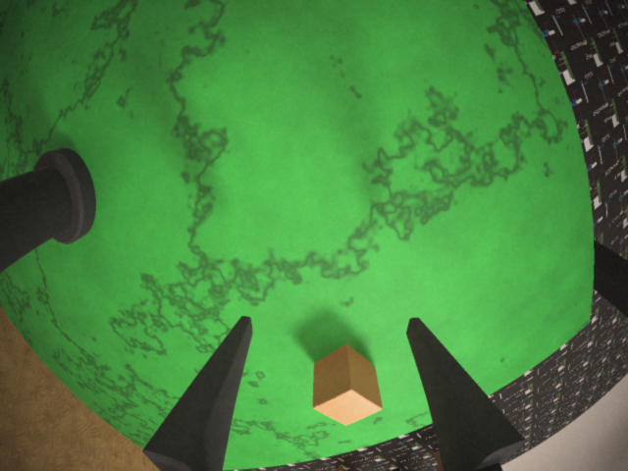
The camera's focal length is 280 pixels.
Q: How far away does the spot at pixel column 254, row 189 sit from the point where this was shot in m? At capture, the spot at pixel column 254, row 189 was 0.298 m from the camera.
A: 0.298
